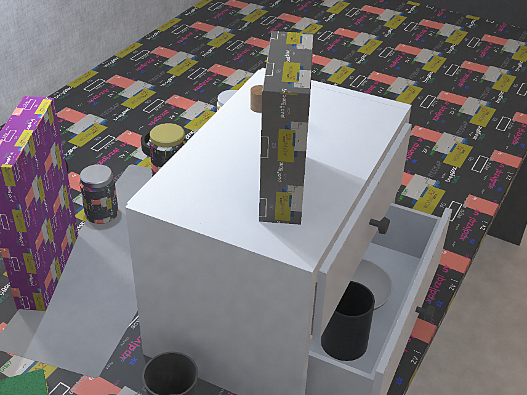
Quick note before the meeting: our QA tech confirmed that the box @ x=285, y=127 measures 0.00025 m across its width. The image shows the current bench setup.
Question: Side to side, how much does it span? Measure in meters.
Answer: 0.00025 m can't be right. It looks like about 0.058 m.

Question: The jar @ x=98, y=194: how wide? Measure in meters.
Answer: 0.067 m

